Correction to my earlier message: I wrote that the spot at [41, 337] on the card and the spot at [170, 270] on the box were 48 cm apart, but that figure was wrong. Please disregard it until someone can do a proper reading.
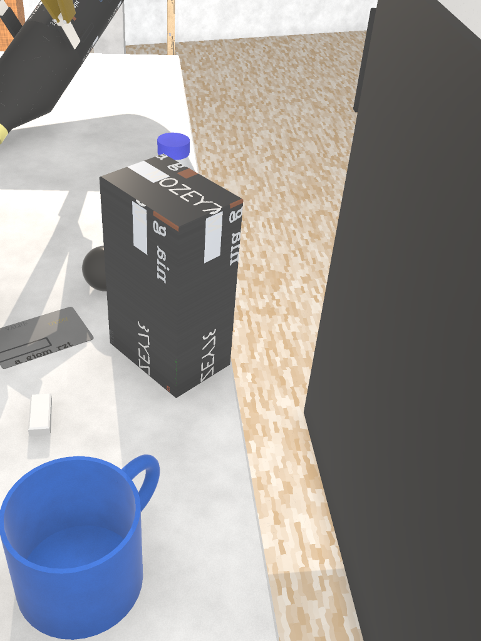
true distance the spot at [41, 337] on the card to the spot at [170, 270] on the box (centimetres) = 19
